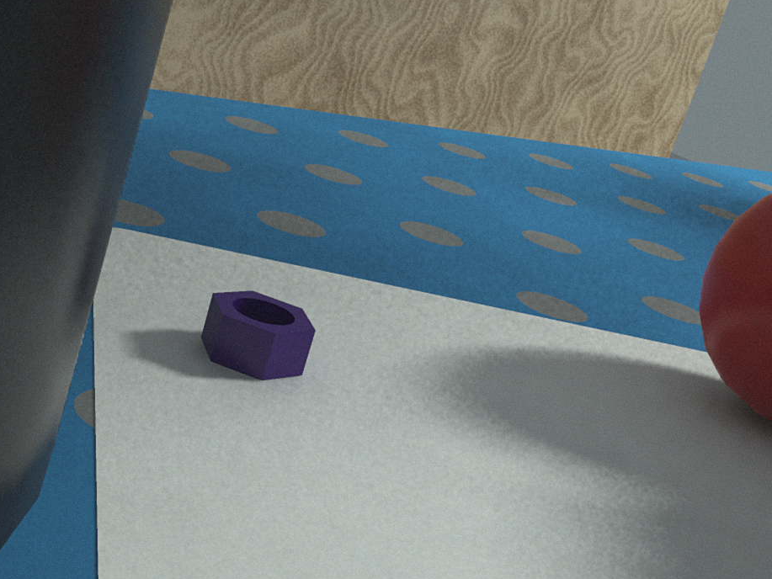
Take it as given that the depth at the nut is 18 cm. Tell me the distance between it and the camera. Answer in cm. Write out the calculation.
Distance from the camera = 18.0 cm (your figure)
There's nothing to calculate: the depth is 18.0 cm.
